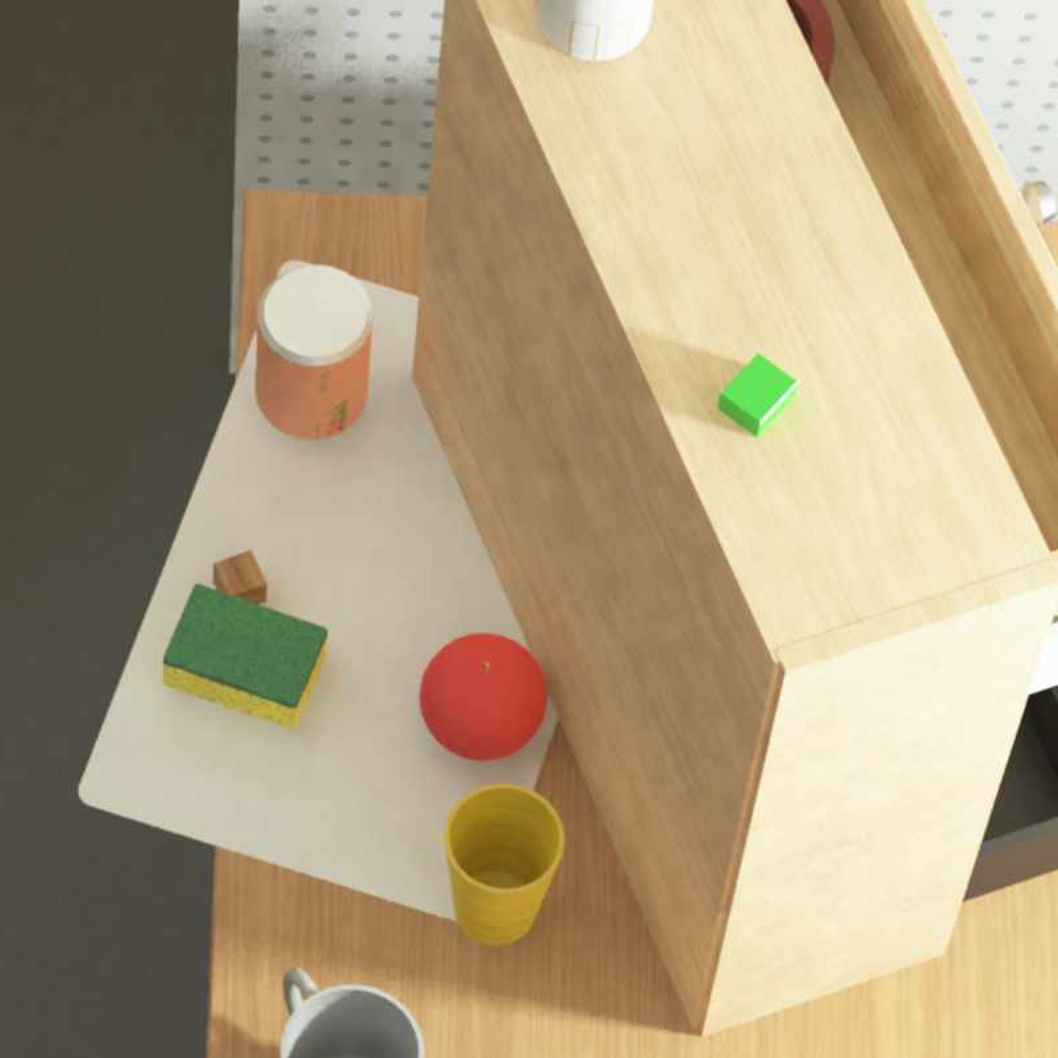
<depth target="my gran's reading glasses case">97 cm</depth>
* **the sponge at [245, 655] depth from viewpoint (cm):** 365
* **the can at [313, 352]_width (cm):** 7
